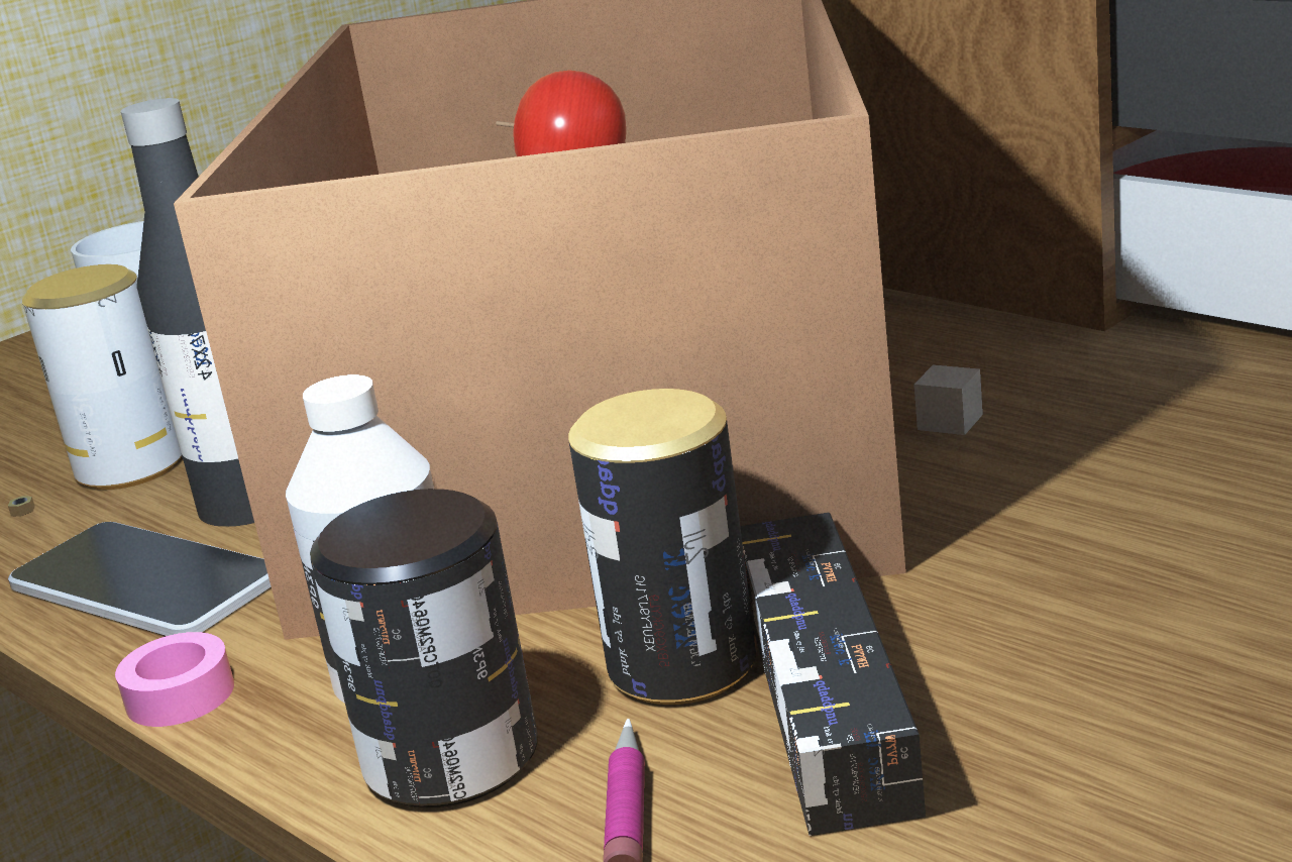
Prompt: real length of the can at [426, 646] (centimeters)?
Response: About 12.6 centimetres, I think.

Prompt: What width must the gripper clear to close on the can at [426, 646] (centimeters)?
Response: Something like 7.2 centimetres.

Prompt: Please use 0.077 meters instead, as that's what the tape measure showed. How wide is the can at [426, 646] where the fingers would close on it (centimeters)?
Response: From what you told me, 7.7 centimetres.

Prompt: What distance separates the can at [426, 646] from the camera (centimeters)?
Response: The depth is 70.1 centimetres.

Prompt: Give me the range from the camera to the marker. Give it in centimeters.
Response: 69.9 centimetres.

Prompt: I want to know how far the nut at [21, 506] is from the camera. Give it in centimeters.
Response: 108 centimetres.

